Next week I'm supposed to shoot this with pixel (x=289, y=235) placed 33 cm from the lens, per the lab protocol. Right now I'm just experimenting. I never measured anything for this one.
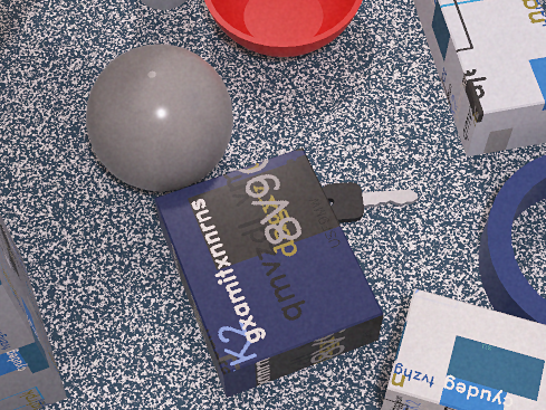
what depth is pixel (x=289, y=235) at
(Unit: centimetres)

around 44.5 centimeters

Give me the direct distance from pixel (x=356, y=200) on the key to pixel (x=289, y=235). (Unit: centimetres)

around 5.2 centimeters

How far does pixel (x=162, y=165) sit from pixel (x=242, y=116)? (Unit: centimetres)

around 7.7 centimeters

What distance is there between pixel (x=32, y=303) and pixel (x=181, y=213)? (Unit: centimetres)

around 7.4 centimeters

